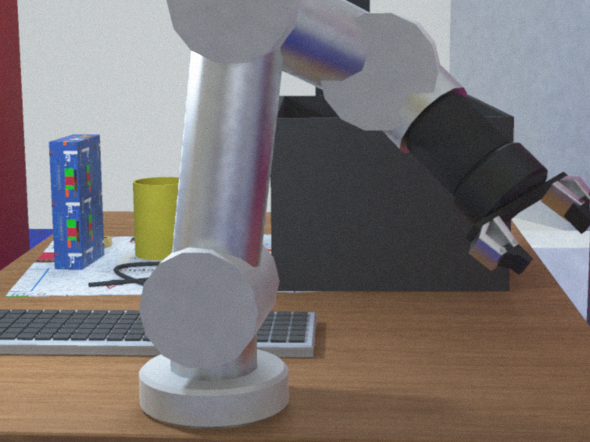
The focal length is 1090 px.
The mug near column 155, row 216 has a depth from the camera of 155.7 centimetres.
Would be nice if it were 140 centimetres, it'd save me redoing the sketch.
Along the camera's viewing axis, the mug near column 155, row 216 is 155.7 centimetres out.
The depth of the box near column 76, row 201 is 149.2 centimetres.
